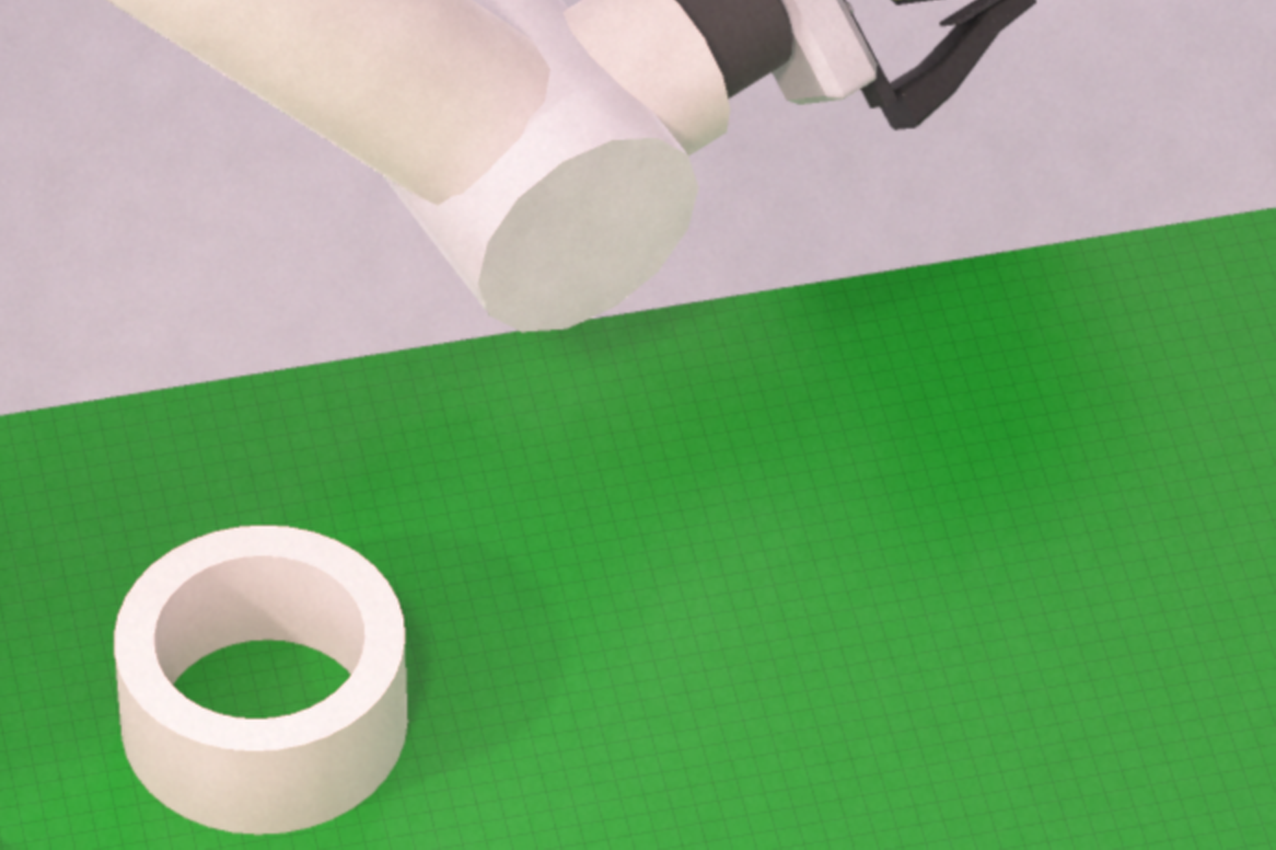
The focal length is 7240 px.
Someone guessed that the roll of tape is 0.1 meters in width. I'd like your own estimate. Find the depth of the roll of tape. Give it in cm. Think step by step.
Physical size ≈ 10.2 cm
Edges: (118, 685), (403, 674)
Size in pixels = √((403 − 118)² + (685 − 674)²) = 285 px
Depth = focal length × physical size ÷ size in pixels = 7240 × 10.2 ÷ 285 = 259.1 cm
